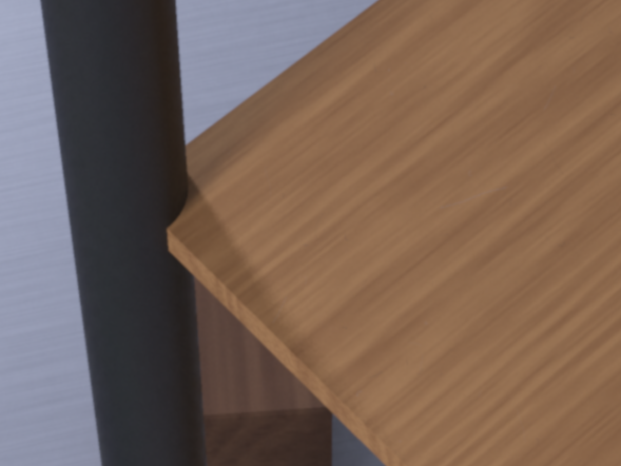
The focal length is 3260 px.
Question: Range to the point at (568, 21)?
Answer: 54.5cm

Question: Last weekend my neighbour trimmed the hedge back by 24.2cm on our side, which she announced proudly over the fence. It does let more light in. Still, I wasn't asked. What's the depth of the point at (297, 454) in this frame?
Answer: 75cm

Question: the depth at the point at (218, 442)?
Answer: 74.2cm

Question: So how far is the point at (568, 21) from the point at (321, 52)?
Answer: 4.2cm

